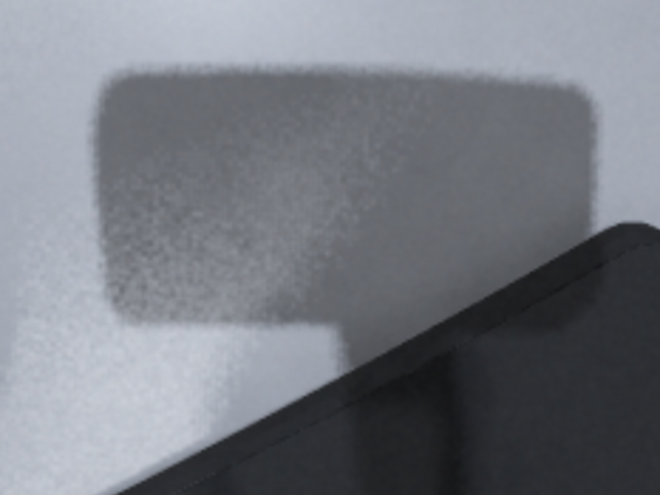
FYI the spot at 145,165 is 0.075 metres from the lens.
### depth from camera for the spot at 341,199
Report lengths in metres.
The camera is 0.078 metres from the spot at 341,199.

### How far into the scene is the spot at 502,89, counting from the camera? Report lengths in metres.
0.076 metres.

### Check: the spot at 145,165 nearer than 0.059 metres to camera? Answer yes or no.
no

